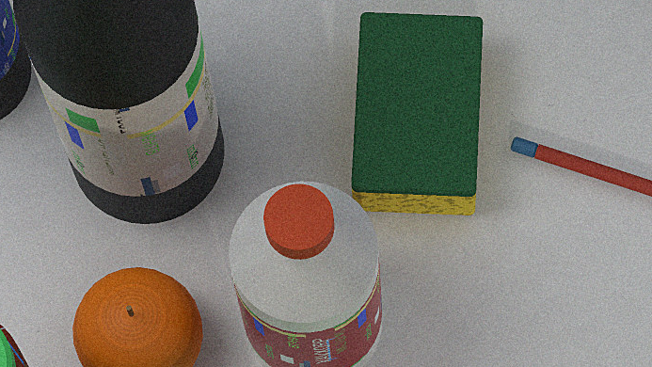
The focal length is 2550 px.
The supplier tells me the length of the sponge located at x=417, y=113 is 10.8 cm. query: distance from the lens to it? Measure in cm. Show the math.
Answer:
True size ≈ 10.8 cm (as stated)
Edge pixels: (412, 213), (420, 14)
Apparent size = √((420 − 412)² + (213 − 14)²) = 199 px
Distance = focal length × true size / apparent size = 2550 × 10.8 / 199 = 138.4 cm
